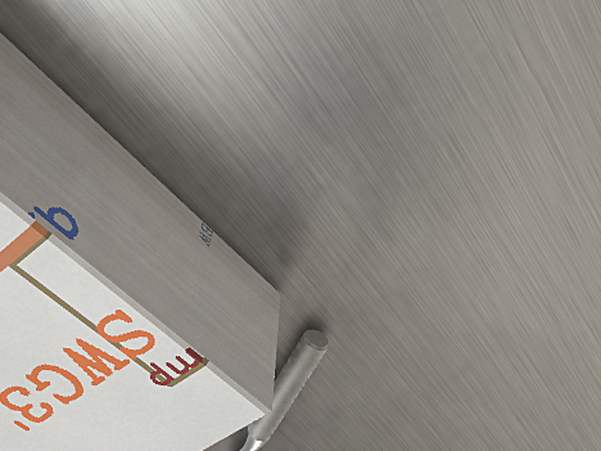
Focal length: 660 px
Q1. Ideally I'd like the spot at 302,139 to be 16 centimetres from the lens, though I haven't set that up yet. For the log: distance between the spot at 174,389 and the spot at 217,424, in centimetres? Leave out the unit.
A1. 1.2

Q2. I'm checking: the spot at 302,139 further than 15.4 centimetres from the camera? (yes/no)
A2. no

